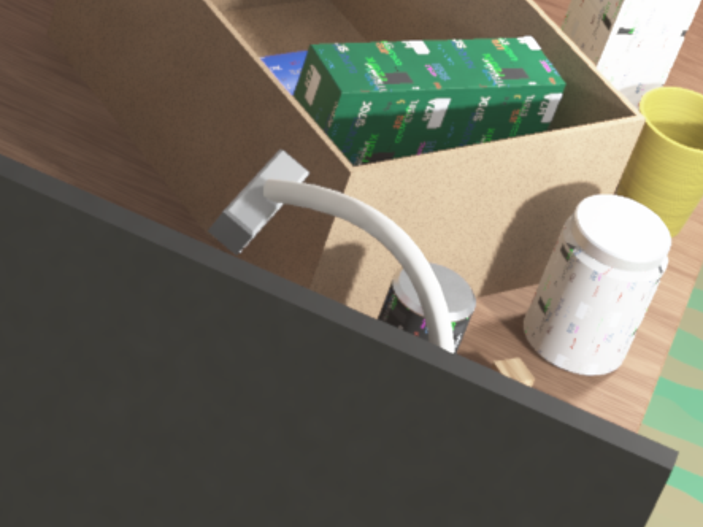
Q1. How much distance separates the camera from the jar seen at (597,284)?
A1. I'd say 2.3 meters.

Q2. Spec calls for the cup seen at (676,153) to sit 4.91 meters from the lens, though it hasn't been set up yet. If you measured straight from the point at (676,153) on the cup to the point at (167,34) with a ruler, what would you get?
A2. Approximately 0.45 meters.

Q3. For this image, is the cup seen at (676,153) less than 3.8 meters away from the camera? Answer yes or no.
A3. yes

